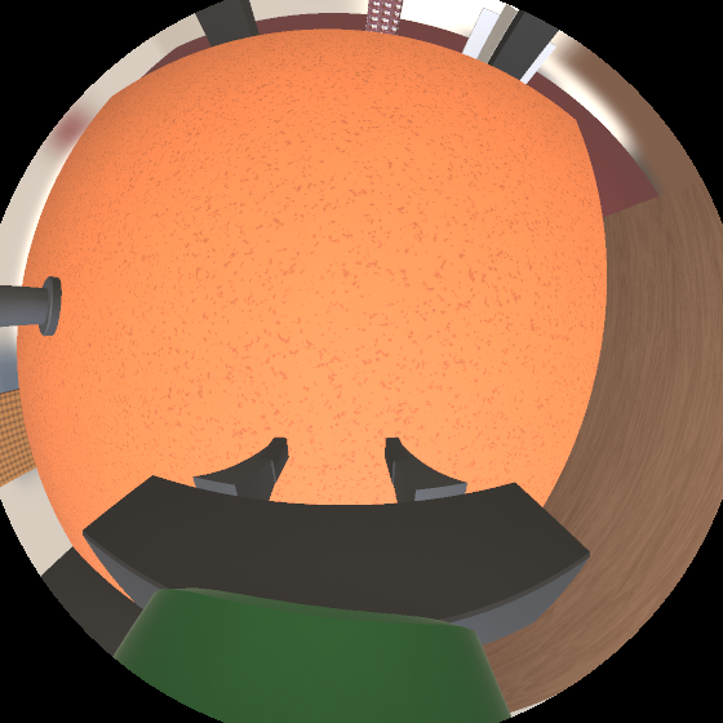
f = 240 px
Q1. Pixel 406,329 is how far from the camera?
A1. Approx. 161mm.

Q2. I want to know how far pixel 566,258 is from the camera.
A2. Approx. 160mm.

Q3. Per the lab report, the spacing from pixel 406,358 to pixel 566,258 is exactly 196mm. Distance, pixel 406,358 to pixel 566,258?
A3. 196mm.

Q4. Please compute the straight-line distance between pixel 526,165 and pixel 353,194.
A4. Approx. 193mm.

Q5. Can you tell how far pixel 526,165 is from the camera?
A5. Approx. 147mm.

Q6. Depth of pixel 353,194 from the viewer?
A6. Approx. 148mm.

